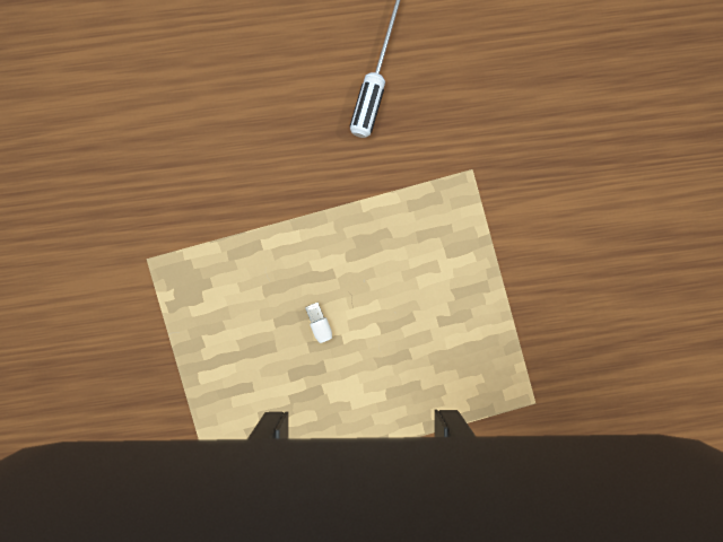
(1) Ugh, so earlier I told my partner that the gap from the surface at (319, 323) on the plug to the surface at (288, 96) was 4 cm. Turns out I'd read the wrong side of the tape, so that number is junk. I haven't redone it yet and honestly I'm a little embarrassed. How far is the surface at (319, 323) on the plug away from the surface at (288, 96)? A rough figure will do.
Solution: It's about 20 cm.
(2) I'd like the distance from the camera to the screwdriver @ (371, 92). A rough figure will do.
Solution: Roughly 42 cm from the viewpoint.
